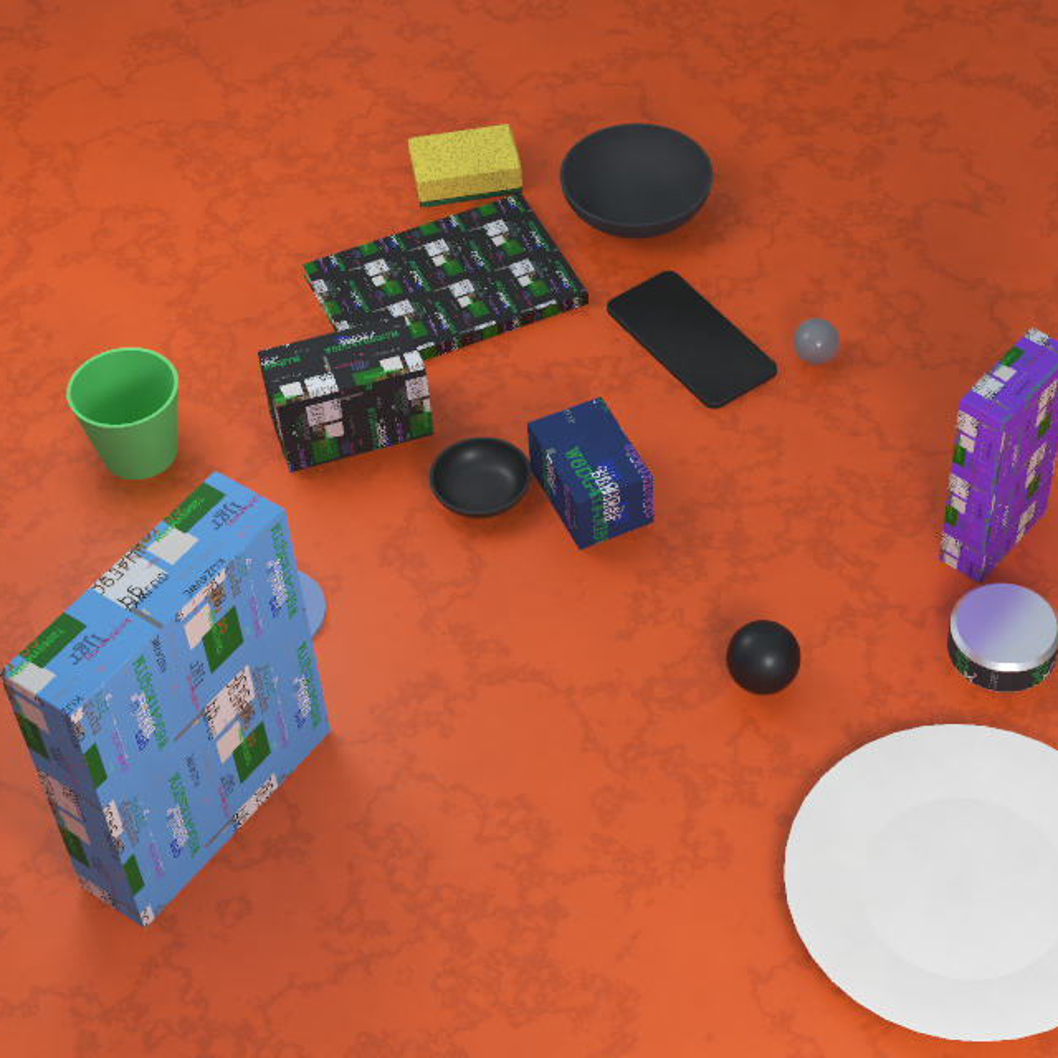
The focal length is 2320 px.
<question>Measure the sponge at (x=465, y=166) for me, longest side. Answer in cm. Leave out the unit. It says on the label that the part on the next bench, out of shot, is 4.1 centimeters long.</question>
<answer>10</answer>
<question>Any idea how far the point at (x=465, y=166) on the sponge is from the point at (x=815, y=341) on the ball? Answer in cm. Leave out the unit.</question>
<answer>38</answer>
